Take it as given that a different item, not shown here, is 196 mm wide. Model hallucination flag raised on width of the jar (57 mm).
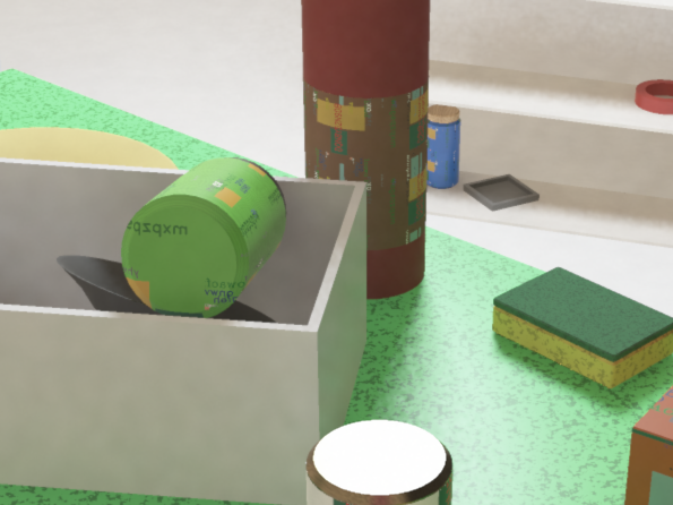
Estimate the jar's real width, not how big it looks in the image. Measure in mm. 70
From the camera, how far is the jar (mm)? 916
